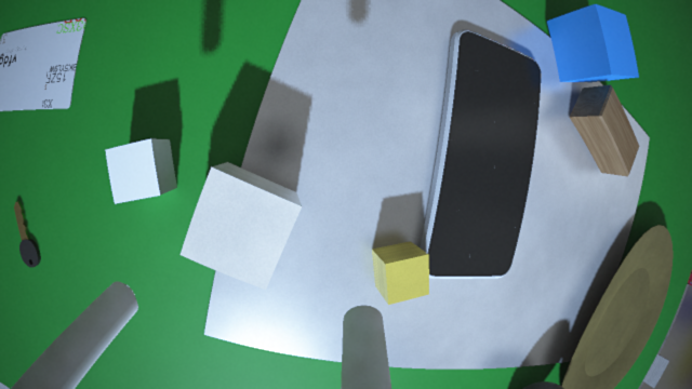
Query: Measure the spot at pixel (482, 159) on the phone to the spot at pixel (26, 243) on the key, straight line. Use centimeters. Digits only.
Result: 28.7
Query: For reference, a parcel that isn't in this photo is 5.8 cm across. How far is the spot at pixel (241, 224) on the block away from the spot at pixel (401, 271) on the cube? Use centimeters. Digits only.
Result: 8
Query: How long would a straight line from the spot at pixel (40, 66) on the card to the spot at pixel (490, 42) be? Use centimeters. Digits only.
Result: 27.2
